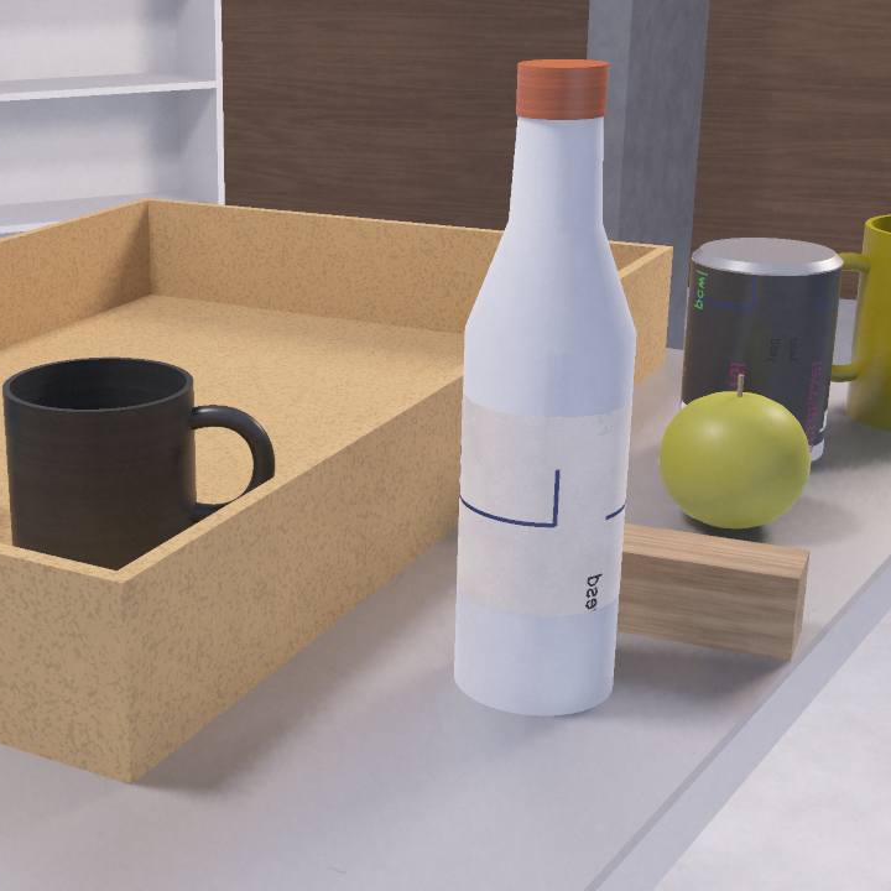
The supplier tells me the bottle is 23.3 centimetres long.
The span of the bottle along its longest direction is 23.3 centimetres.
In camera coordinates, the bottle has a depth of 55.1 centimetres.
